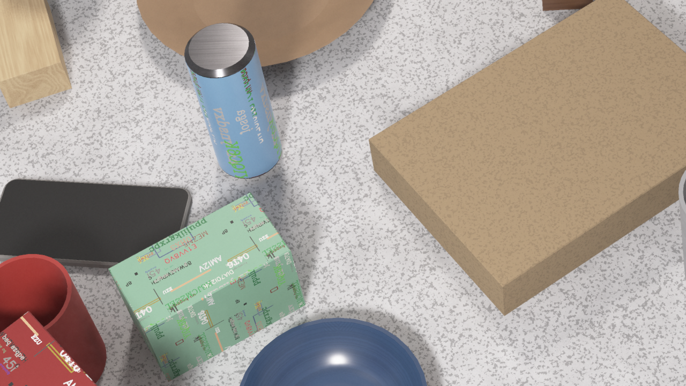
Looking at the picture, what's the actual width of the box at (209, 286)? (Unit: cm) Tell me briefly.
Width-wise, the box at (209, 286) comes in at 11.9 centimetres.

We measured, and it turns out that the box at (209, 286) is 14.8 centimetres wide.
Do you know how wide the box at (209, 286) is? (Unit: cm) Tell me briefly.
The box at (209, 286) measures 14.8 centimetres across.

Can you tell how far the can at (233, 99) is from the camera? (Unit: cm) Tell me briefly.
The can at (233, 99) has a depth from the camera of 132.6 centimetres.

